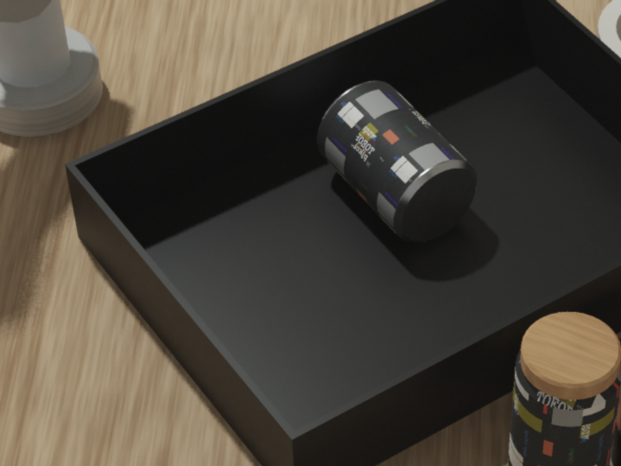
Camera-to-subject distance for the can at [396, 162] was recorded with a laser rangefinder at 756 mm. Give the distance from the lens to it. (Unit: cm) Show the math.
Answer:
Distance ≈ 75.6 cm (as stated)
No estimate is needed, so the answer is 75.6 cm.
